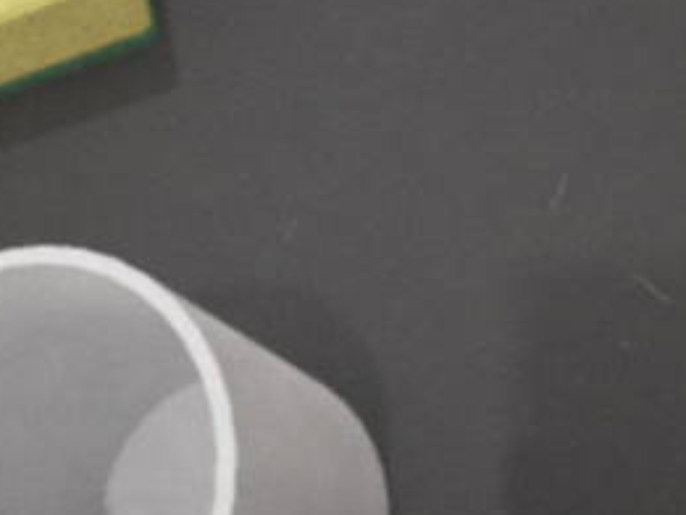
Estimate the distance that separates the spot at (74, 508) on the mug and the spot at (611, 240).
16.1 cm
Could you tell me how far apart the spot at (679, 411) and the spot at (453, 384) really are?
5.9 cm
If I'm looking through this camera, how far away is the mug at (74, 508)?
25.6 cm
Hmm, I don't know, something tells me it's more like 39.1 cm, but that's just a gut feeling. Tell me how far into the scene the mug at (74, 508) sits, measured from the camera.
25.6 cm
